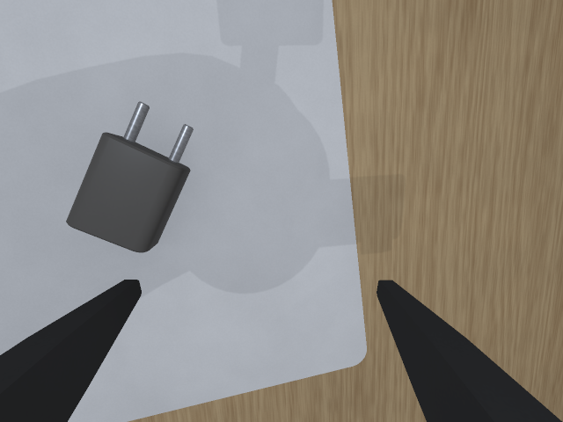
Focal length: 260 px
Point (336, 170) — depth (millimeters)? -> about 131 mm
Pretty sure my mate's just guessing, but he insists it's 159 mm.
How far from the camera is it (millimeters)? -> about 131 mm
